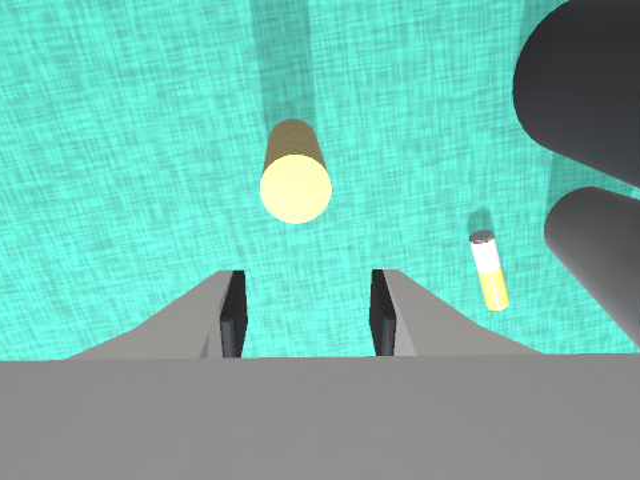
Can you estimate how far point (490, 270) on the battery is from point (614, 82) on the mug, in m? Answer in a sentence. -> The 3D distance between point (614, 82) on the mug and point (490, 270) on the battery comes to 0.132m.
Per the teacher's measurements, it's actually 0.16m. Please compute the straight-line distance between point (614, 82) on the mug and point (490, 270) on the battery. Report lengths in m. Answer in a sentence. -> Going straight from point (614, 82) on the mug to point (490, 270) on the battery covers 0.16m.
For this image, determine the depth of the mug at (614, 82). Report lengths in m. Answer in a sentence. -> The depth of the mug at (614, 82) is 0.215m.
